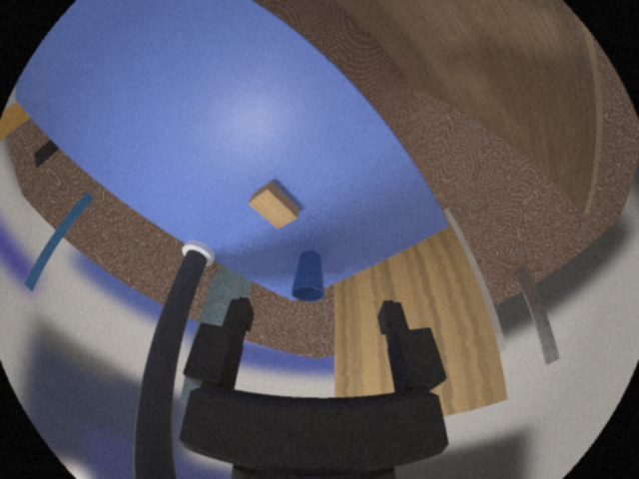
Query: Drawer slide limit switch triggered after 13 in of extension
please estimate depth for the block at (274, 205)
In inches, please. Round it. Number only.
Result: 14
